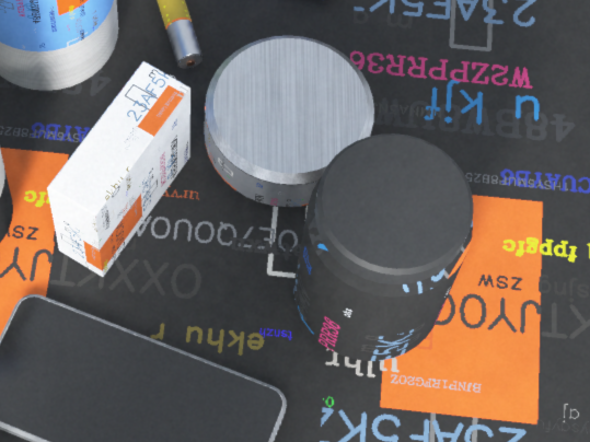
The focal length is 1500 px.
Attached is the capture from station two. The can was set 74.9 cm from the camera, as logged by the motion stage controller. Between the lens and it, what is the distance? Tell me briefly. I'll go with the given 74.9 cm.
